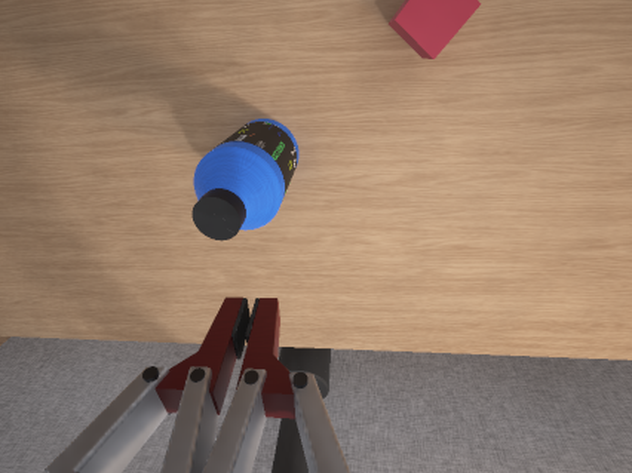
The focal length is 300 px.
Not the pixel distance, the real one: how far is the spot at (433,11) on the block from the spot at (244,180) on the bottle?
16.8 centimeters

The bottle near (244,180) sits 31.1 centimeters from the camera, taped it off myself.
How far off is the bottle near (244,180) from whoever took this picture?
31.1 centimeters

